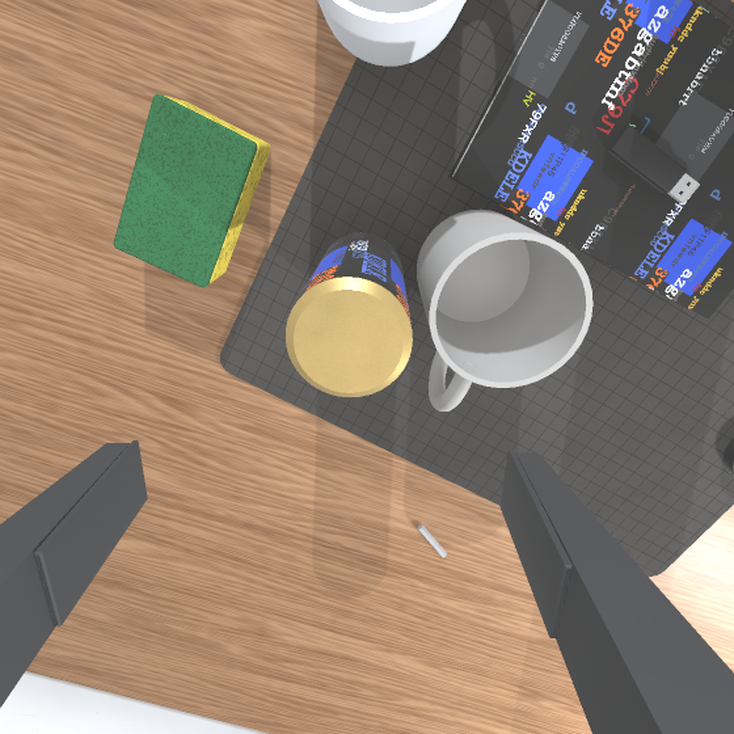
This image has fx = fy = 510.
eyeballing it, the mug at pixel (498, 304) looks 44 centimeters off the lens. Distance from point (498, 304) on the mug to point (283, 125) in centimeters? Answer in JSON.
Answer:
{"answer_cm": 17.3}
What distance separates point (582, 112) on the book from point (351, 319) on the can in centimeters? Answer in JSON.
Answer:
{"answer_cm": 18.1}
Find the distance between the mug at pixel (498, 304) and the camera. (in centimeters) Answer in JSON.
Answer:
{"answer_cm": 33.1}
